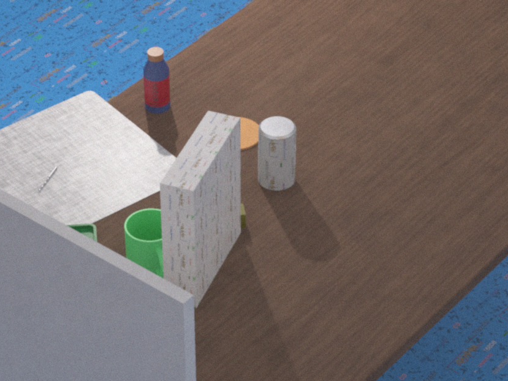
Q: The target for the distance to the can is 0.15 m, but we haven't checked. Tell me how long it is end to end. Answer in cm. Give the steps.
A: Distance from the camera ≈ 302.0 cm
Endpoints: (277, 116), (277, 190)
Apparent size = 190 - 116 = 74 px
Focal length ≈ 1720 px
Physical size = distance from the camera * apparent size / focal length = 302.0 * 74 / 1720 = 13.0 cm
